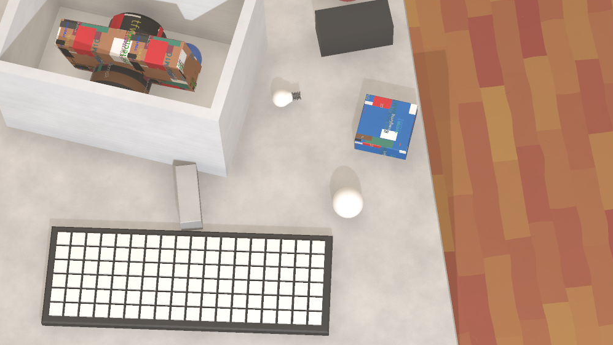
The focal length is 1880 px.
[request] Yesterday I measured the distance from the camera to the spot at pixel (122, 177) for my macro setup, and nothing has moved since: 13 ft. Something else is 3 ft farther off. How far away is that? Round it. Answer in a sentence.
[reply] Going by the figure you gave, it's 16 ft.
